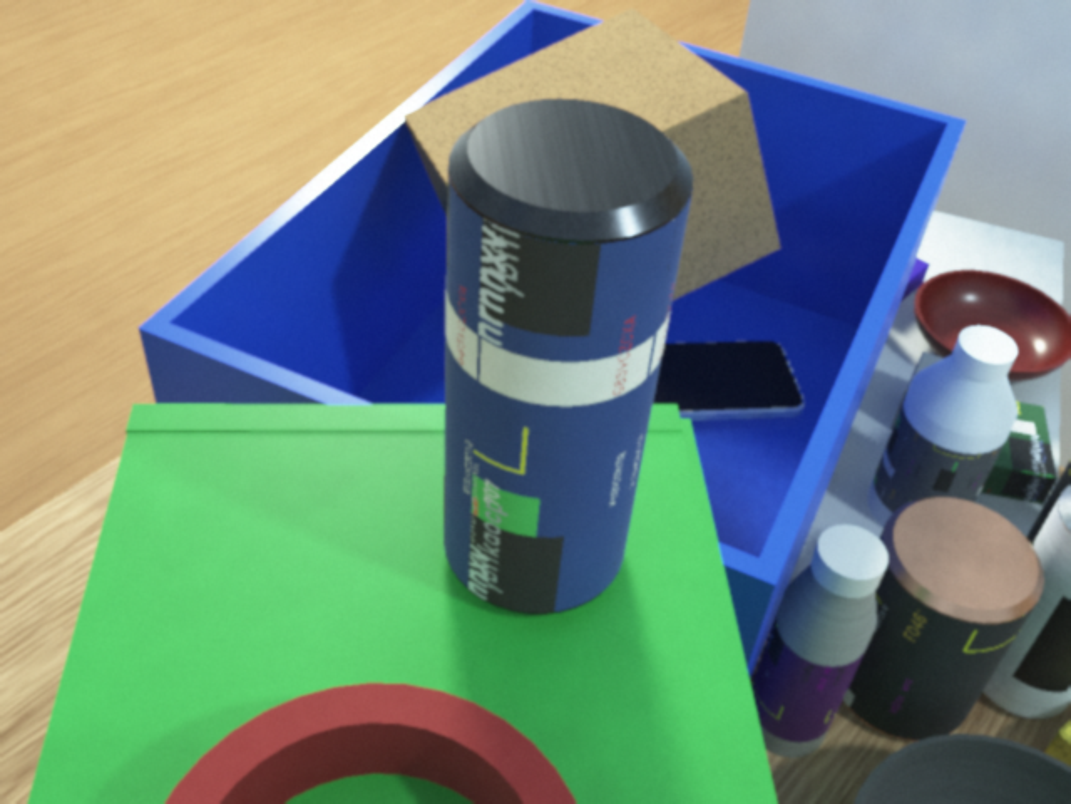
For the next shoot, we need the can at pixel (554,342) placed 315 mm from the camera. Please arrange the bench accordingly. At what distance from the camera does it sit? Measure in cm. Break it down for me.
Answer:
Physical size ~ 5.0 cm
Edges: (445, 355), (659, 358)
Apparent size = sqrt((659 - 445)**2 + (358 - 355)**2) = 214 px
Focal length ~ 1140 px
Distance = focal length * physical size / apparent size = 1140 * 5.0 / 214 = 26.6 cm
